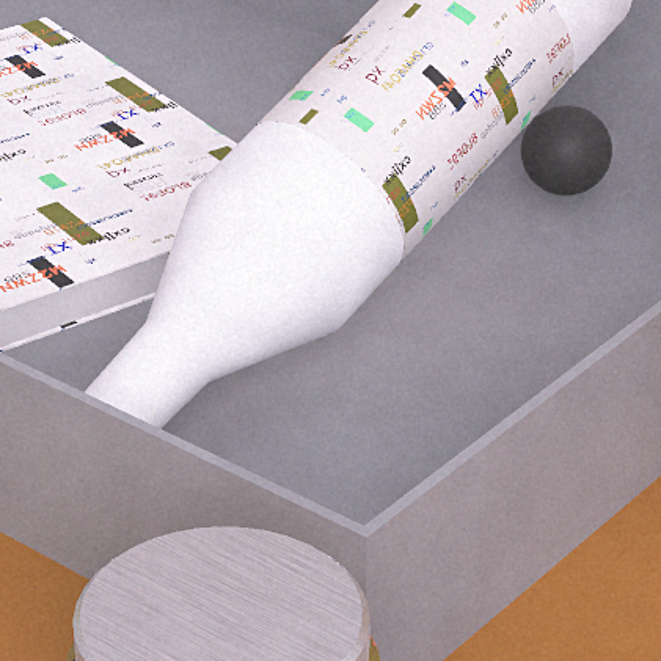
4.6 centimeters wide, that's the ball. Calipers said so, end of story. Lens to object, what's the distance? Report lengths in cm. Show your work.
Actual size ≈ 4.6 cm (from the question)
Endpoints: (520, 150), (611, 150)
Apparent size = 611 − 520 = 91 px
Focal length ≈ 2360 px
Distance = focal length × actual size / apparent size = 2360 × 4.6 / 91 = 119.3 cm
